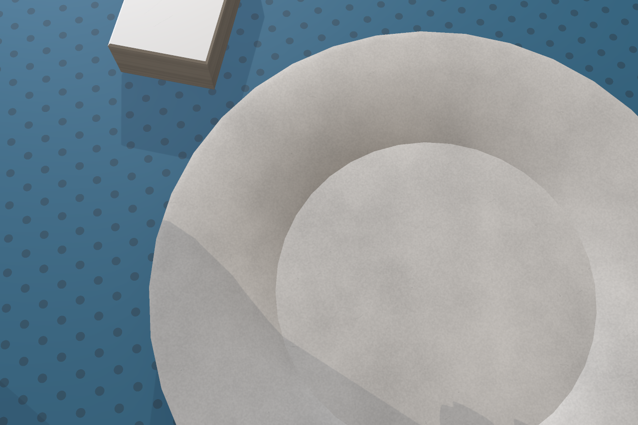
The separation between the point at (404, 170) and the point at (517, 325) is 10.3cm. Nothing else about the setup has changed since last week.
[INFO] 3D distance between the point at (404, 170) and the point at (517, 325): 10.3cm
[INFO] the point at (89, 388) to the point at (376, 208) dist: 17.8cm
